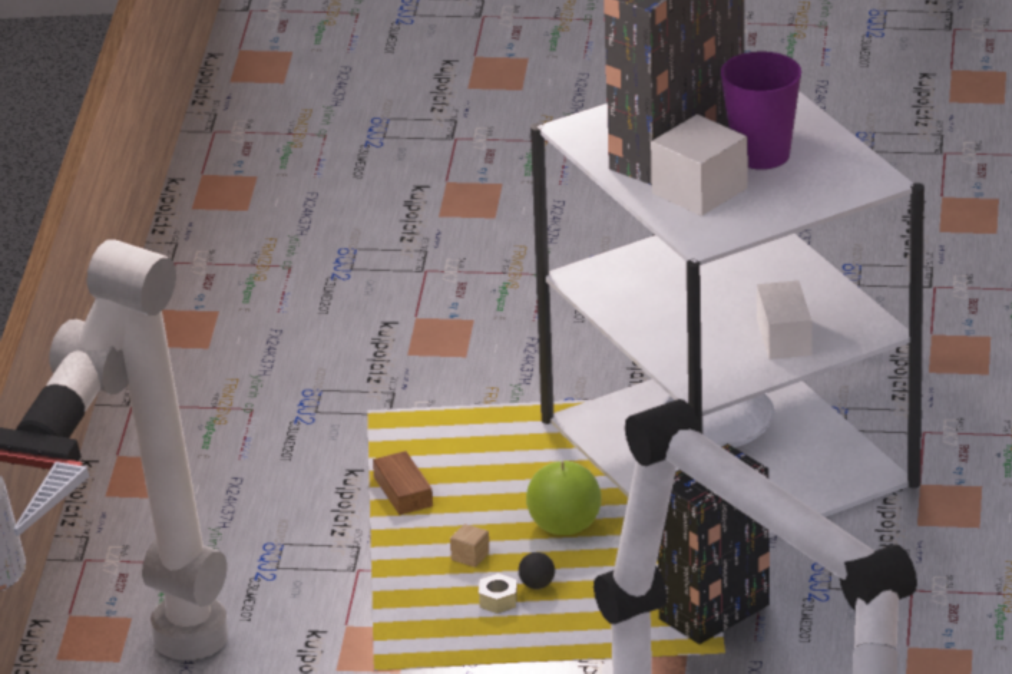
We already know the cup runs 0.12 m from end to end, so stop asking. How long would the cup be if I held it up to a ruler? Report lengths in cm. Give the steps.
Actual size ≈ 12.0 cm (your figure)
So the length is 12.0 cm.
